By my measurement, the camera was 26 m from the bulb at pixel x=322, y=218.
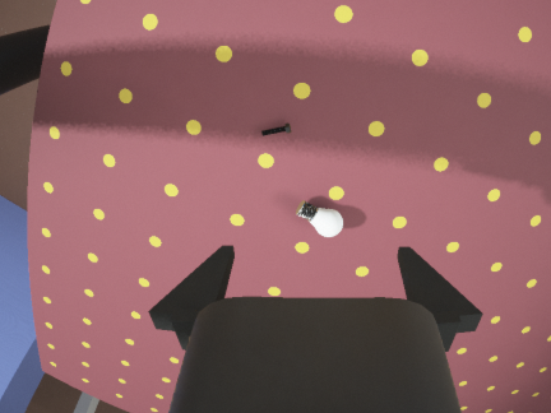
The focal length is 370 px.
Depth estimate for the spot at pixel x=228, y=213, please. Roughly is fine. 29 cm
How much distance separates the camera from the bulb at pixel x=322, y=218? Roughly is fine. 26 m can't be right. It looks like about 26 cm.
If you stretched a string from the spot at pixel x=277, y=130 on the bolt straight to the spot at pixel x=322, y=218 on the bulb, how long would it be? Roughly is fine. 7 cm
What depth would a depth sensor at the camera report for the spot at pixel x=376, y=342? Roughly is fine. 9 cm
